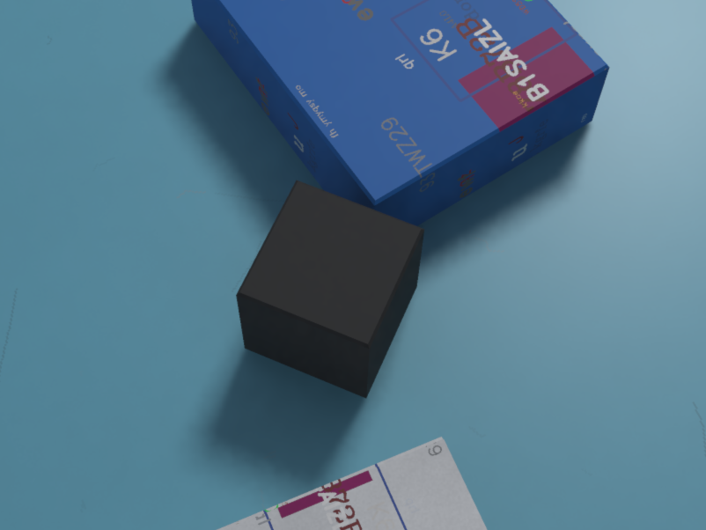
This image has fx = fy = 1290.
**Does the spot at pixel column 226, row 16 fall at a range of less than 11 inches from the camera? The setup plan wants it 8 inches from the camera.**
No.

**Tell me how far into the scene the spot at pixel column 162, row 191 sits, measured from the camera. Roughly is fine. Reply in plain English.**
The spot at pixel column 162, row 191 is at a depth of 14 inches.

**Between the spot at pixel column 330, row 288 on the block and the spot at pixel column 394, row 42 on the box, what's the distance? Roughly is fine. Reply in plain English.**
The direct distance between the spot at pixel column 330, row 288 on the block and the spot at pixel column 394, row 42 on the box works out to 3 inches.

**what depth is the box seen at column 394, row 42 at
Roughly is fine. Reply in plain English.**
The camera sees the box seen at column 394, row 42 at a depth of 14 inches.

